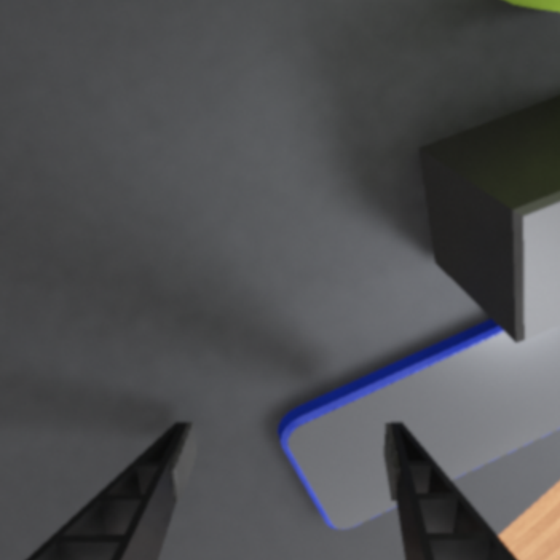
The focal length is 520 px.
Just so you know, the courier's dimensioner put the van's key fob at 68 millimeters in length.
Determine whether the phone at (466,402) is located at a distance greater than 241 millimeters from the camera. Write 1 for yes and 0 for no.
0
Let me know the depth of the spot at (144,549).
123 millimeters
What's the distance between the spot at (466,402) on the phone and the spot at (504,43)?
119 millimeters
